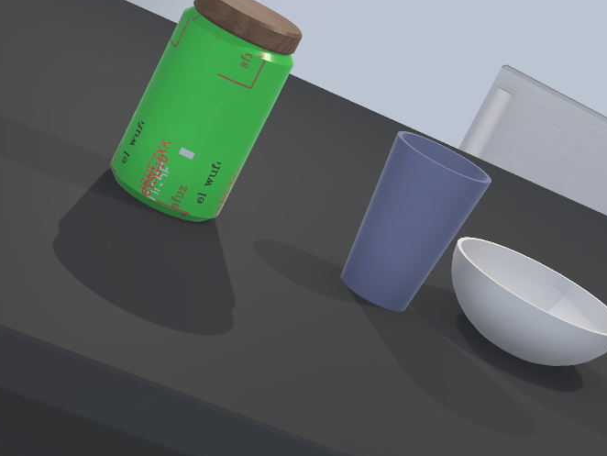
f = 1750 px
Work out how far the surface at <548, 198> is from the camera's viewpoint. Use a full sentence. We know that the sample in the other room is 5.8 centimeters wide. The camera sees the surface at <548, 198> at a depth of 176.8 centimeters.
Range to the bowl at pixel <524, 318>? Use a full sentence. The bowl at pixel <524, 318> sits 113.6 centimeters from the camera.
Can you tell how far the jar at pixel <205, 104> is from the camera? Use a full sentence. The range from the camera to the jar at pixel <205, 104> is 107.4 centimeters.
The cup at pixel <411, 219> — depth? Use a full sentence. The cup at pixel <411, 219> is at a depth of 111.2 centimeters.
